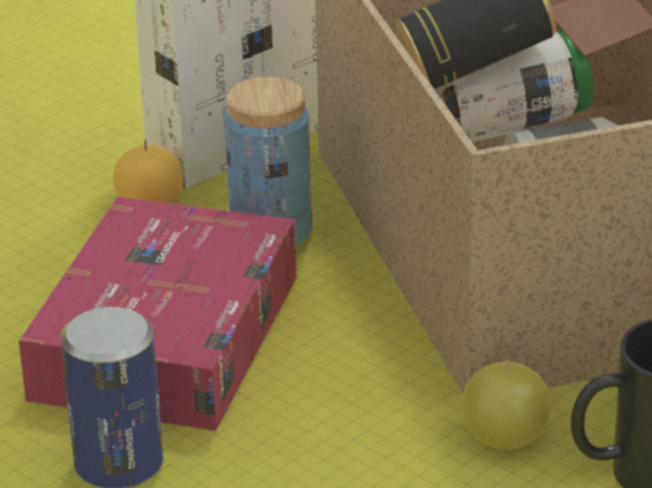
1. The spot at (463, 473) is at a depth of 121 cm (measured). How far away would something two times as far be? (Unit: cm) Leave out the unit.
242
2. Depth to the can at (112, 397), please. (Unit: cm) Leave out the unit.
117
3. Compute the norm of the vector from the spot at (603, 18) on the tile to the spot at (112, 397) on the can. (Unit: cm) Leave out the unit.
45
